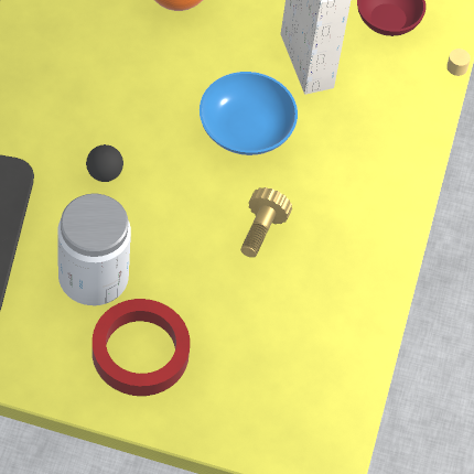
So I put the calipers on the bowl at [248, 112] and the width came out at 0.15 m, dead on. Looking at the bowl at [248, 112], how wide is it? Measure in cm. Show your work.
Real span = 15.0 cm (as stated)
Answer: 15.0 cm
